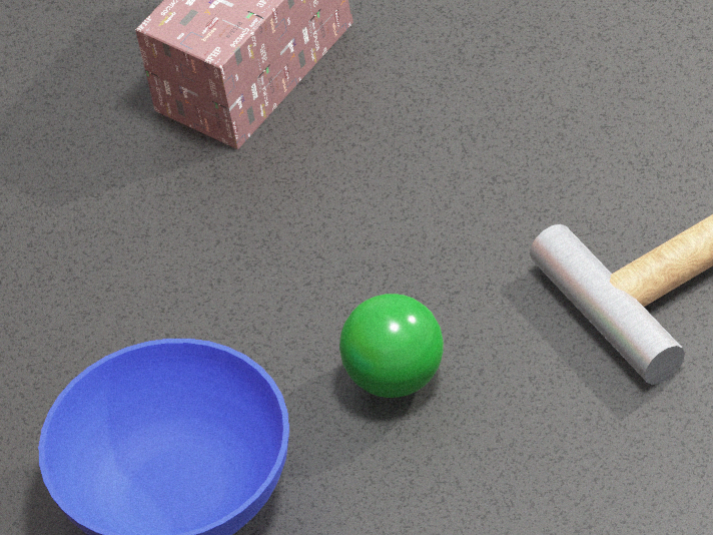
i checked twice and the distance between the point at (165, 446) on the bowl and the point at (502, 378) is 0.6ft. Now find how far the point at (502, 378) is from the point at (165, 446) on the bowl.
0.6ft
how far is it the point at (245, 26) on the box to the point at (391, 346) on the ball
approx. 0.8ft
